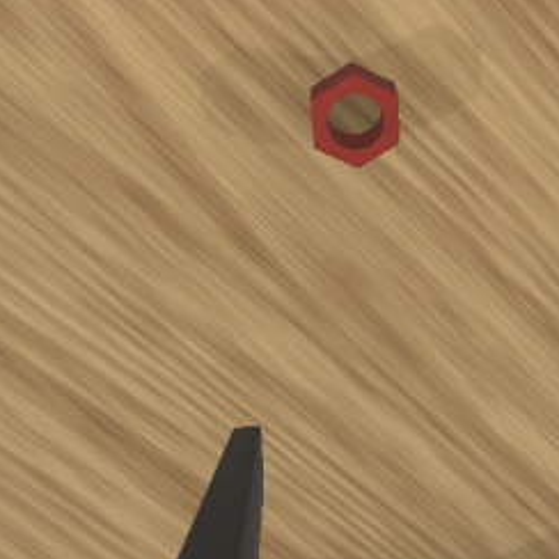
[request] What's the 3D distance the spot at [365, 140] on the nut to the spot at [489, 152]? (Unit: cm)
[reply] 3.1 cm
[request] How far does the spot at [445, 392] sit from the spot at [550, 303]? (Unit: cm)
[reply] 3.7 cm
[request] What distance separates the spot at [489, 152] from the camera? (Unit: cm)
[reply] 21.6 cm
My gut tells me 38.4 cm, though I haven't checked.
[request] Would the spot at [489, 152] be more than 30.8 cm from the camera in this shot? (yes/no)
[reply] no
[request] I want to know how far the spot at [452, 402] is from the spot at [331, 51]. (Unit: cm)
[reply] 10.1 cm
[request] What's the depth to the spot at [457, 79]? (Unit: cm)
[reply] 20.7 cm
